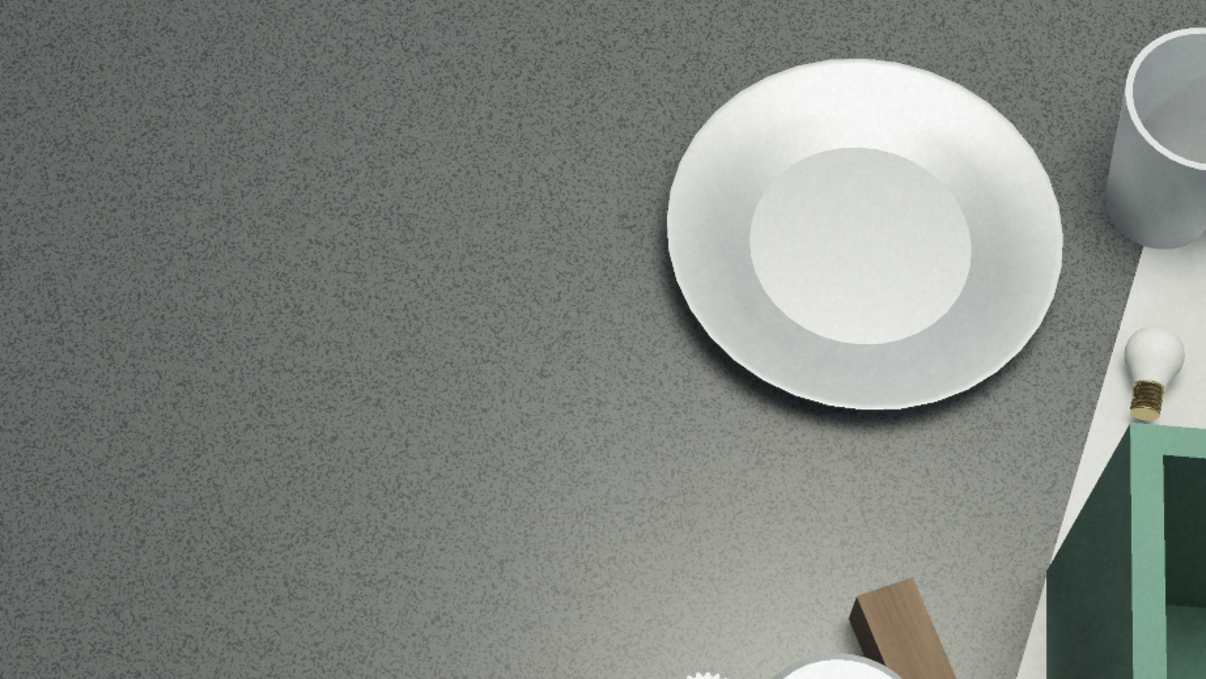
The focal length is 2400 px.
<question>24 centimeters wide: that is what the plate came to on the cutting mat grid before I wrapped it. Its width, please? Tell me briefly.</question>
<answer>Using the given value, 24 centimeters.</answer>
